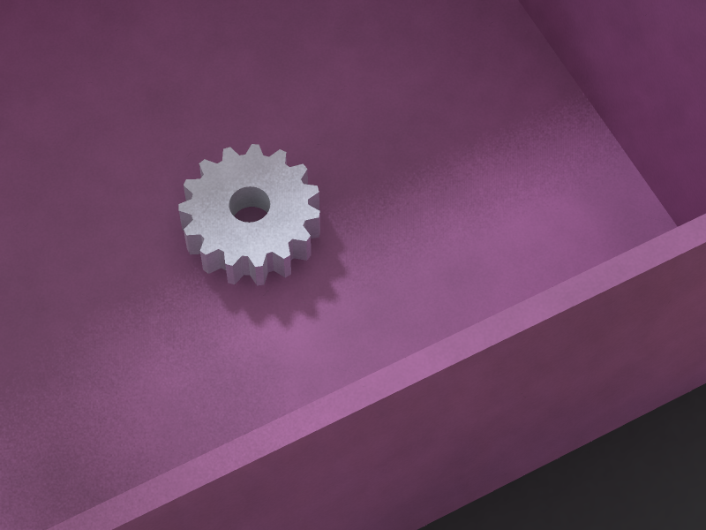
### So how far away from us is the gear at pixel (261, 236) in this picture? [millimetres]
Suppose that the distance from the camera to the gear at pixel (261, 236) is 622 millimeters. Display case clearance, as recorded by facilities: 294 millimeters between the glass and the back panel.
622 millimeters

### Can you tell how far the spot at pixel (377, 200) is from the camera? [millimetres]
~648 millimeters

